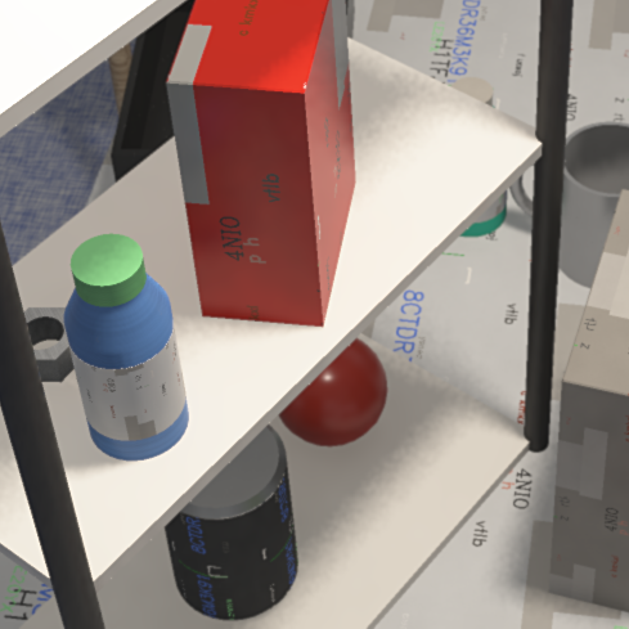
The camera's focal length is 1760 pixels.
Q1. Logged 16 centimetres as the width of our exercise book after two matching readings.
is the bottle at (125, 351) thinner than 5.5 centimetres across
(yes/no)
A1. yes

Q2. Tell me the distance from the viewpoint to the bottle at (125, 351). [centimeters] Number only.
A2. 74.4

